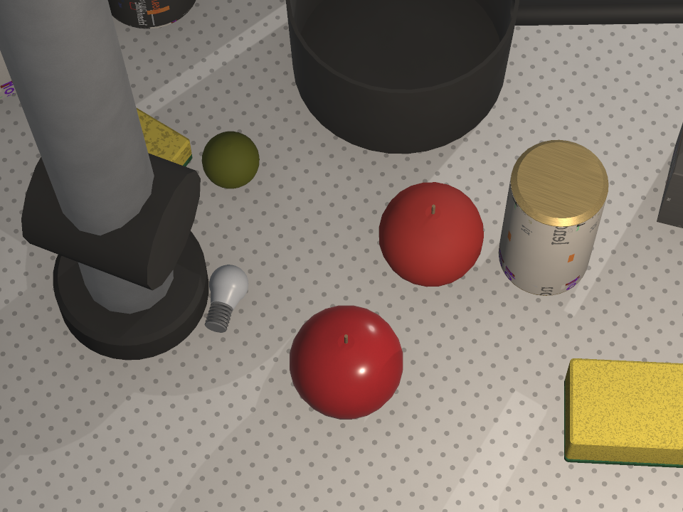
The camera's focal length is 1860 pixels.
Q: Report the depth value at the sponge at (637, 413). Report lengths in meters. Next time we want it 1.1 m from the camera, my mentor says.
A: 1.27
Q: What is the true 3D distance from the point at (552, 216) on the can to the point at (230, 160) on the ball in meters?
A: 0.25
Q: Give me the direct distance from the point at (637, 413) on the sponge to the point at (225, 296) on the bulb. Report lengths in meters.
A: 0.3
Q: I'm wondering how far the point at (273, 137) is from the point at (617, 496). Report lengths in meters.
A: 0.37
